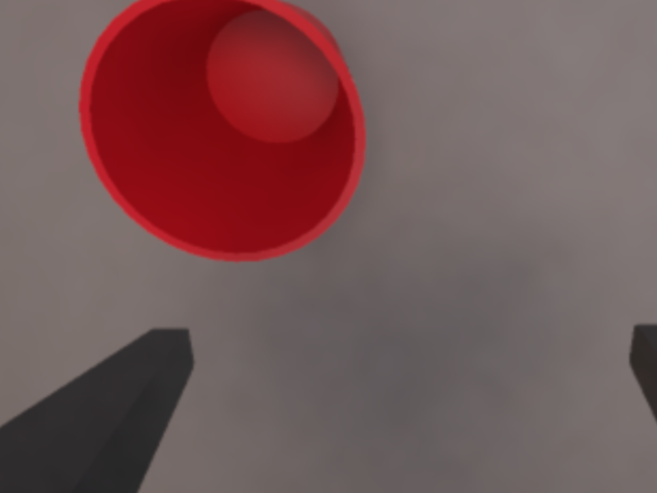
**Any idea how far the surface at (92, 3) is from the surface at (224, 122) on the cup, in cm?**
Approx. 6.4 centimeters

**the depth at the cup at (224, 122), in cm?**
Approx. 27.2 centimeters

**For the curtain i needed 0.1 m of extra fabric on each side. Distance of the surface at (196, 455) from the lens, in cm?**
Approx. 36.2 centimeters

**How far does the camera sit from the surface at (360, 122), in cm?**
Approx. 19 centimeters

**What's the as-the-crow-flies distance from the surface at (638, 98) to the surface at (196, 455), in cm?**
Approx. 27.9 centimeters

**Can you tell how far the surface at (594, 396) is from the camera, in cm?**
Approx. 31.8 centimeters

